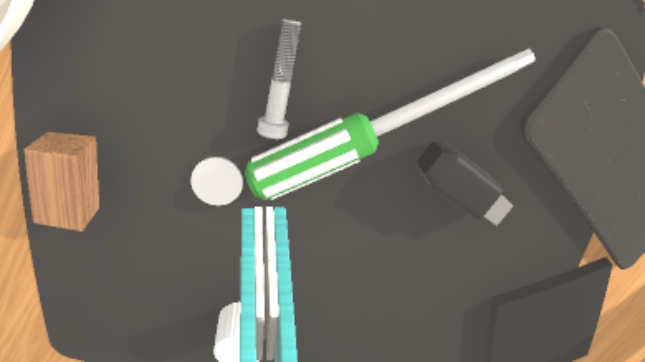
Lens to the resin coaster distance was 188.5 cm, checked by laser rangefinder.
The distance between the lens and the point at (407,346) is 25.4 cm.
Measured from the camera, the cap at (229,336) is 20.4 cm away.
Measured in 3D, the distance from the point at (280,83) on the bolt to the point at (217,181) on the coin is 5.4 cm.
